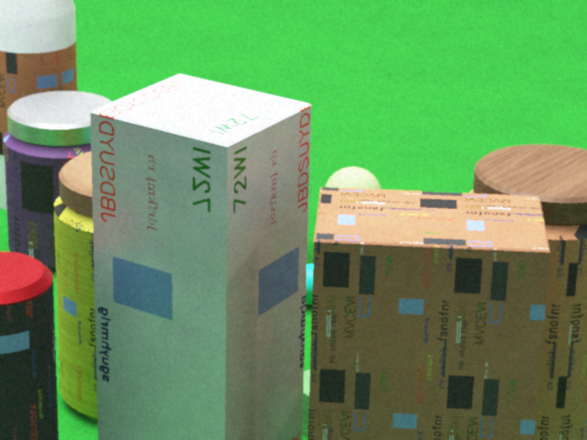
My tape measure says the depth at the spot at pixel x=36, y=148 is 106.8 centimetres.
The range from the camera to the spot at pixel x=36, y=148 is 106.8 centimetres.
